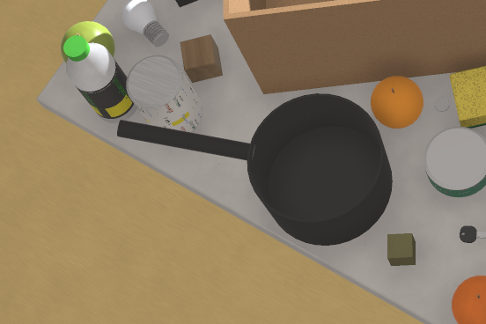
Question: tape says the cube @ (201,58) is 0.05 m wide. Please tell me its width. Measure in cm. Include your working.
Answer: Physical span = 5.0 cm (your figure)
There's nothing to calculate: the width is 5.0 cm.
